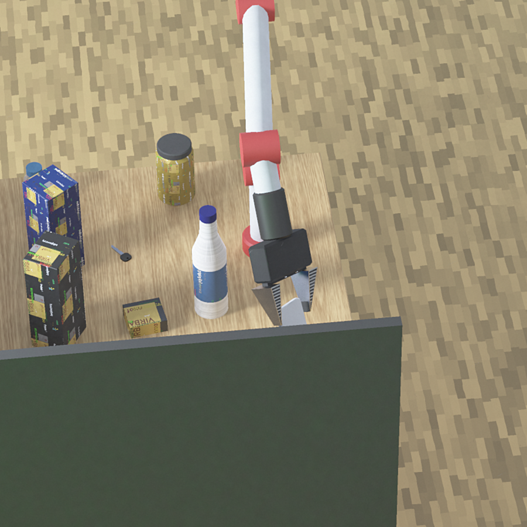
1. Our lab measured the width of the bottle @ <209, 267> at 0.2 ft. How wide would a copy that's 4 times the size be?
0.8 ft
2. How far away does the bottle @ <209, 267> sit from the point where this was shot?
about 15.9 ft
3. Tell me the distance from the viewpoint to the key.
about 16.6 ft
